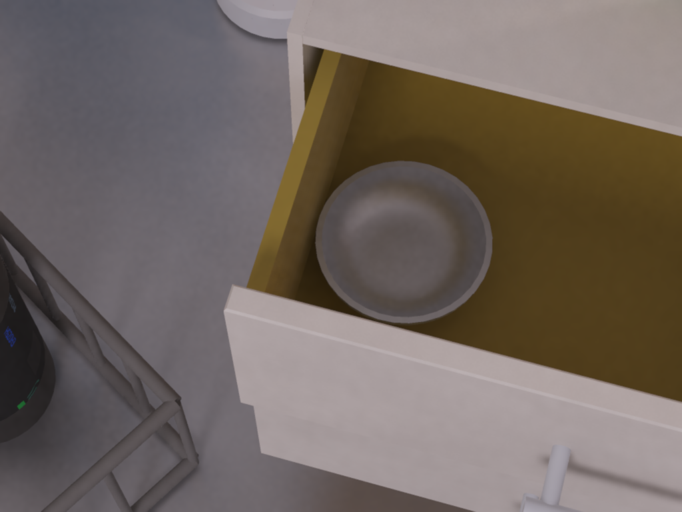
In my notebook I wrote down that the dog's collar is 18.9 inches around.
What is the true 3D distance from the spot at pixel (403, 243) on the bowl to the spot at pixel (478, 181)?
A straight line from the spot at pixel (403, 243) on the bowl to the spot at pixel (478, 181) would be 2.1 inches long.
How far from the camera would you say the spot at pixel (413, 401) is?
The distance from the camera to the spot at pixel (413, 401) is 25.1 inches.
